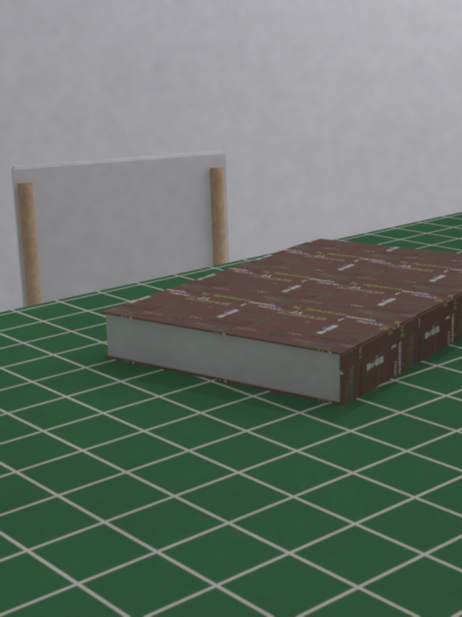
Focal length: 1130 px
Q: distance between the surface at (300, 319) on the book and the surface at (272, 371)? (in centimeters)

4.7 centimeters

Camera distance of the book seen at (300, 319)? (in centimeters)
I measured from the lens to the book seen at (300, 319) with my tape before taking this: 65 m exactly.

I think there's been a mix-up: it looks like 65.2 centimeters, not 65 m.

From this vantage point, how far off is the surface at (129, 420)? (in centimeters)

58.4 centimeters

